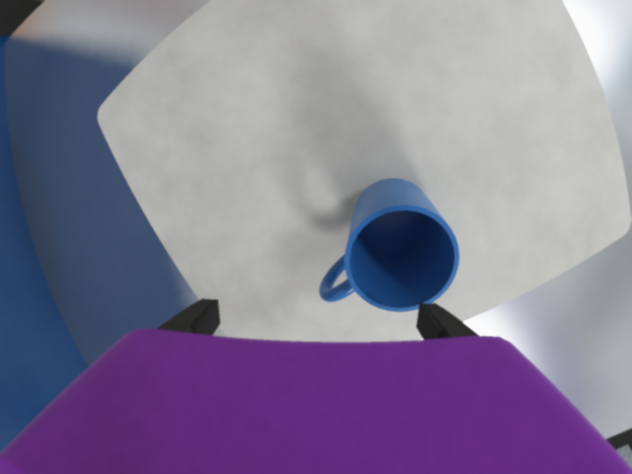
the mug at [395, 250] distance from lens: 26.2 cm.
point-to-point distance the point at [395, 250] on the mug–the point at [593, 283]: 23.6 cm.
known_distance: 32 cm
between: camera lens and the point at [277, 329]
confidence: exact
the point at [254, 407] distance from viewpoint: 5.3 cm.
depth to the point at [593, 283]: 23.9 cm.
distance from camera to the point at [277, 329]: 32 cm.
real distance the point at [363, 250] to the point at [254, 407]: 19.8 cm.
